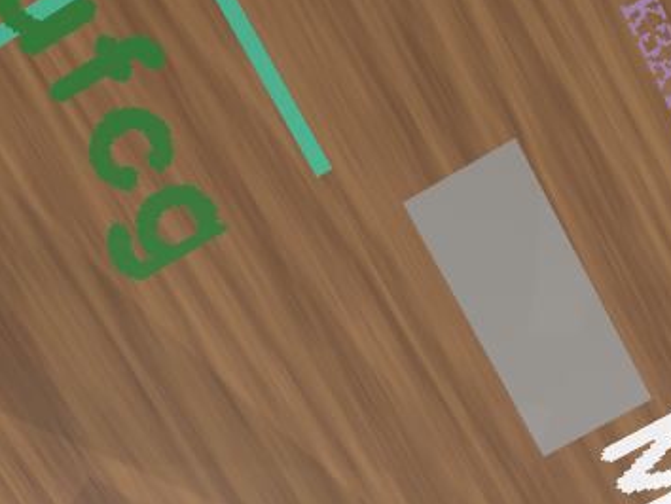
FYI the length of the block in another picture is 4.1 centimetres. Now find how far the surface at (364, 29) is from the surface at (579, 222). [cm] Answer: roughly 4.6 centimetres
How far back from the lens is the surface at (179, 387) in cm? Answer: roughly 14.2 centimetres
